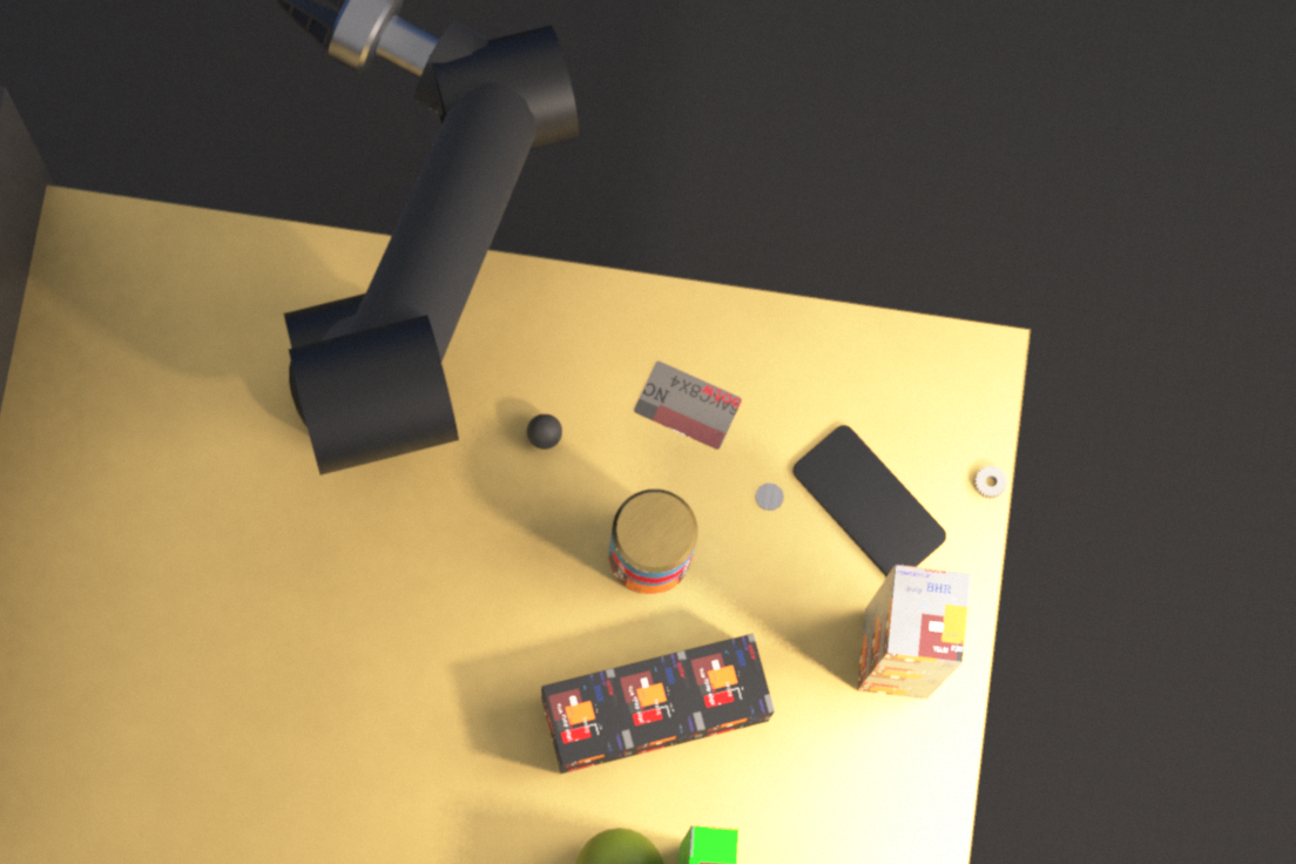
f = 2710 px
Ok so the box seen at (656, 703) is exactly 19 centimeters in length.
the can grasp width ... 7 centimeters
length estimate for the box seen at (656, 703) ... 19 centimeters
